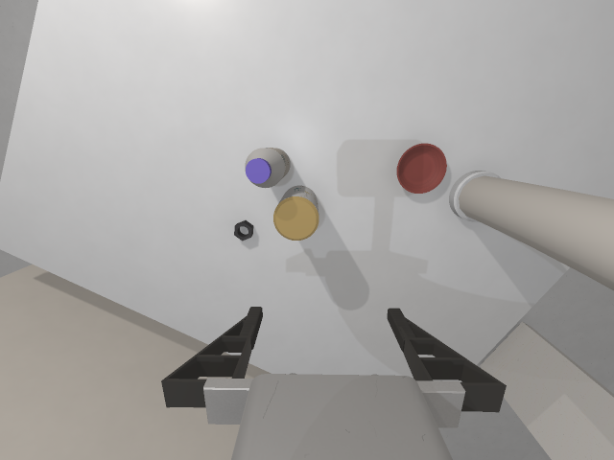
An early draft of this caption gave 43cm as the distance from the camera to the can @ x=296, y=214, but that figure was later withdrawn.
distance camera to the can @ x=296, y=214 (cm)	38
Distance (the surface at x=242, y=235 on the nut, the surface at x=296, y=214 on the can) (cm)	17
